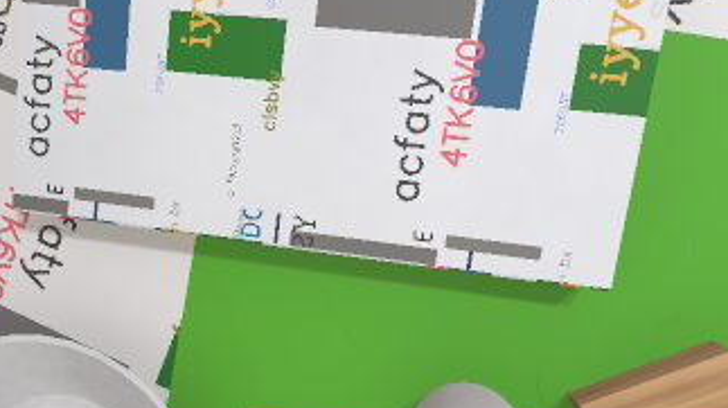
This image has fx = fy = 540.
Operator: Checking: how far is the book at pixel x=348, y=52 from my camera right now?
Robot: It's 8 inches away.
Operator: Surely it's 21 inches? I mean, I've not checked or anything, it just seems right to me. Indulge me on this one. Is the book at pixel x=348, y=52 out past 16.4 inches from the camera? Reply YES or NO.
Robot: NO.
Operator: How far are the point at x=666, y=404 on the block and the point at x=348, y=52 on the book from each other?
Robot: approx 6.9 inches
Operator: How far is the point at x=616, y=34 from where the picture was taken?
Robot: Maybe 7.9 inches.
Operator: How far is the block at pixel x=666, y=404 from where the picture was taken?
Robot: Around 8.3 inches.
